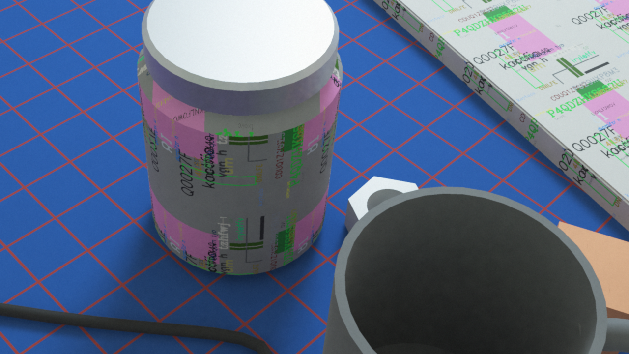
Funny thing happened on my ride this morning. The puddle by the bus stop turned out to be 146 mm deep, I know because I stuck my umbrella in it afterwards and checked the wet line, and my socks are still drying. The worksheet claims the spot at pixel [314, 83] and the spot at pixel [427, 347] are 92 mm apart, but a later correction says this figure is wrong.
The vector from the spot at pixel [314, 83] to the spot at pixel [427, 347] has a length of 116 mm.
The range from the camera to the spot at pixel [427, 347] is 328 mm.
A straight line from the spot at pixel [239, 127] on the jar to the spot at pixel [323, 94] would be 34 mm long.
